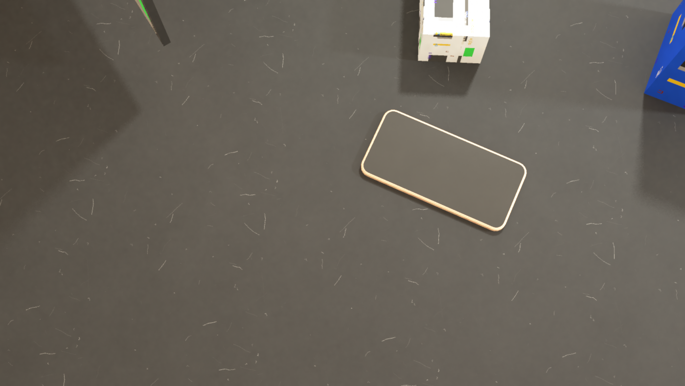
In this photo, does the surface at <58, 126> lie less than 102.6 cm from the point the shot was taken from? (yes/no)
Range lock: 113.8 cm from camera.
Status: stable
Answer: no
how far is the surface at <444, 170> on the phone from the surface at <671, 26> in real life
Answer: 34.1 cm
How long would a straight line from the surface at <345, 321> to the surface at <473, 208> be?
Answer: 20.4 cm
